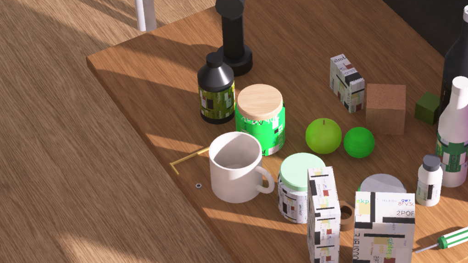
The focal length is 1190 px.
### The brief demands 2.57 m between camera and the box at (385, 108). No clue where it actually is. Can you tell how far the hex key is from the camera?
about 2.15 m

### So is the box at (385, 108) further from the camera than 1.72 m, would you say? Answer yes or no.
yes

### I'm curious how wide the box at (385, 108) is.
about 0.07 m

